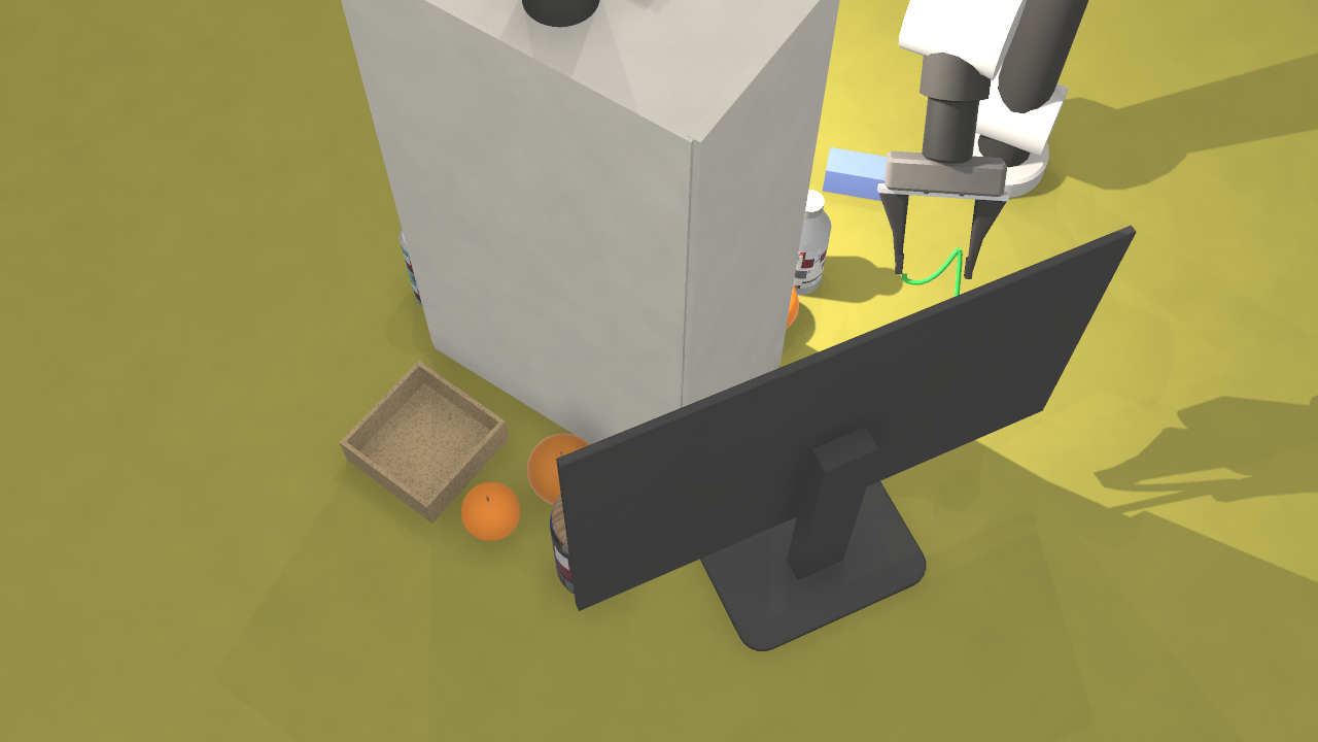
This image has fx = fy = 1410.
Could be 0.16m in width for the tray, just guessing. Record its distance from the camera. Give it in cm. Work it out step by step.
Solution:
Physical size ~ 14.0 cm
Edges: (381, 399), (470, 480)
Size in pixels = sqrt((470 - 381)**2 + (480 - 399)**2) = 120 px
Distance from the camera = focal length * physical size / size in pixels = 1410 * 14.0 / 120 = 164.5 cm
